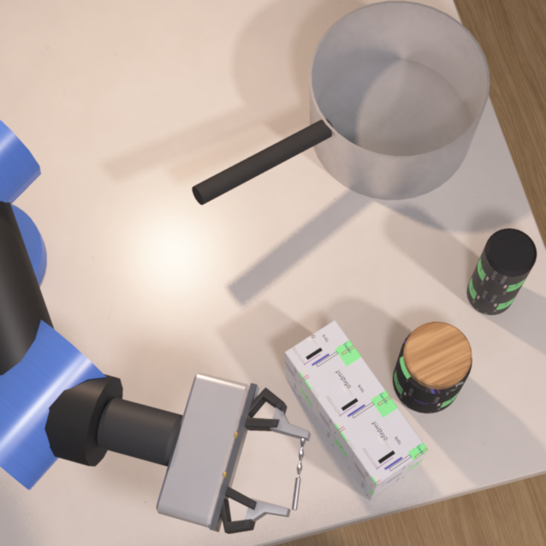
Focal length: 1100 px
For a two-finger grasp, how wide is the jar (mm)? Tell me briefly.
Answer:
Somewhere near 71 mm.
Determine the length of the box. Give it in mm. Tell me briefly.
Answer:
close to 177 mm
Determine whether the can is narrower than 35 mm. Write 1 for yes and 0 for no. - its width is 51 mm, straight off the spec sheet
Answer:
0
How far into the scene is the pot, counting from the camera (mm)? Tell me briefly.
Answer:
That's 1336 mm.
